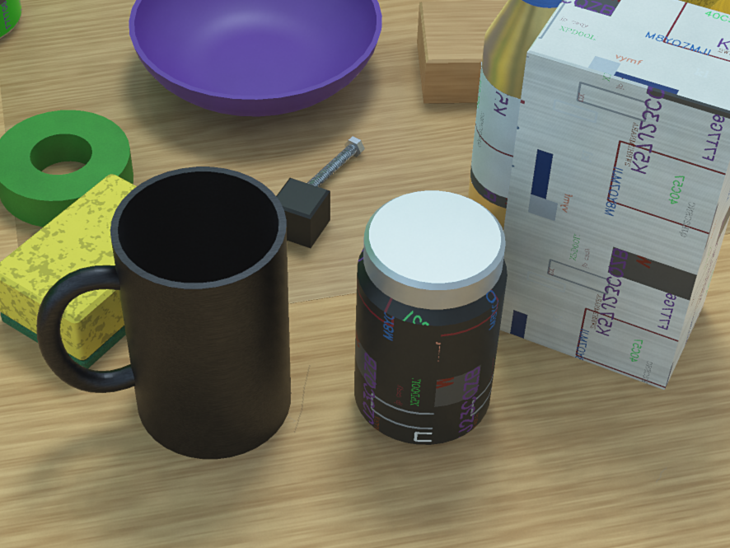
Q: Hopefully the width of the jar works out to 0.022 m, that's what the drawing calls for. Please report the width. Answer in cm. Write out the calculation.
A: Distance ≈ 59.5 cm
Opposite edges: (356, 315), (501, 319)
Size in the image = √((501 - 356)² + (319 - 315)²) = 145 px
Focal length ≈ 1430 px
Real size = distance × size in the image / focal length = 59.5 × 145 / 1430 = 6.0 cm
